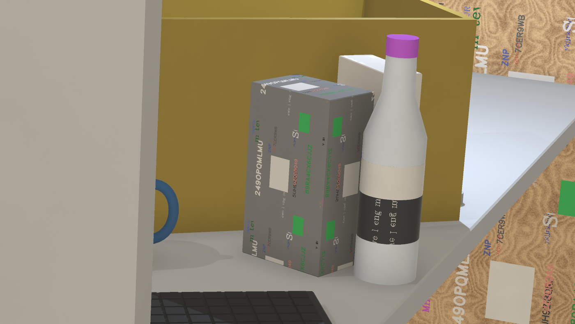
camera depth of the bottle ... 141 cm
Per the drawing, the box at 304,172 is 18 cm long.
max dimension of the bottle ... 23 cm
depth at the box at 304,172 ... 141 cm
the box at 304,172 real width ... 11 cm
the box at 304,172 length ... 18 cm
